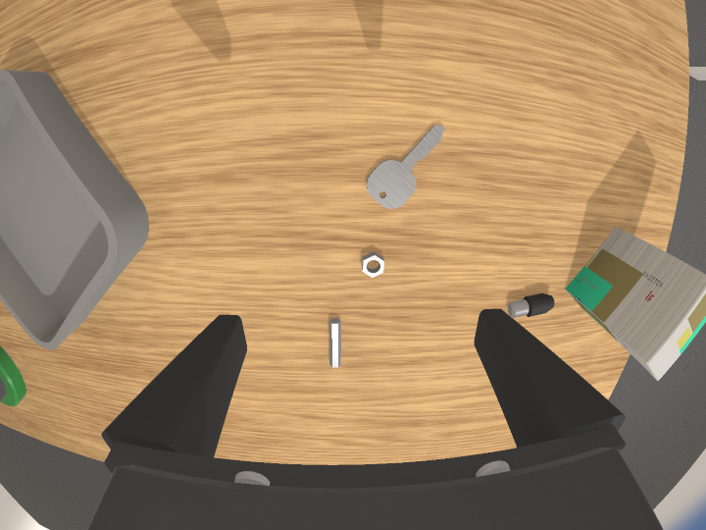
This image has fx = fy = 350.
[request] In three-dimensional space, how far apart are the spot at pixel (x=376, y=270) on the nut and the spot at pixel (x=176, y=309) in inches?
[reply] 5.6 inches.
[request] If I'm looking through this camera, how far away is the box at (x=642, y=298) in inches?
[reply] 6.5 inches.
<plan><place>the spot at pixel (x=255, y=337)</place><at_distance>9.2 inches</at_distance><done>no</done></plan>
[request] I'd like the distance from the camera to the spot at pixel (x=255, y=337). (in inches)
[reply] 9.3 inches.
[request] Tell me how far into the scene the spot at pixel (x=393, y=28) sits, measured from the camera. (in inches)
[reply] 6.5 inches.
